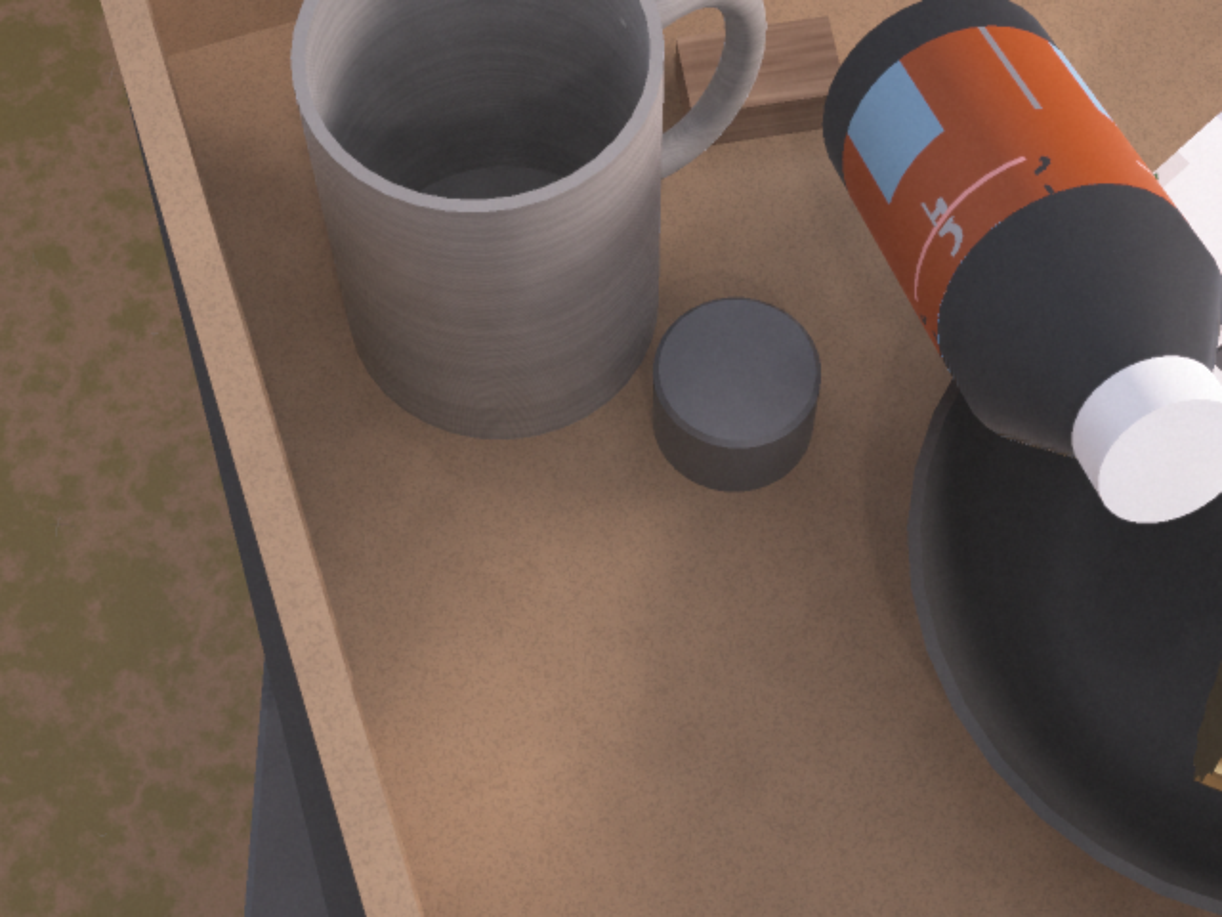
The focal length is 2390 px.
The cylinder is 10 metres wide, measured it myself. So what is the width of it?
Roughly 0.039 metres. The 10 metres figure must have the wrong number or unit.
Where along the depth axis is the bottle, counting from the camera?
0.459 metres.
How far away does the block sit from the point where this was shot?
0.622 metres.
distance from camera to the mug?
0.607 metres.
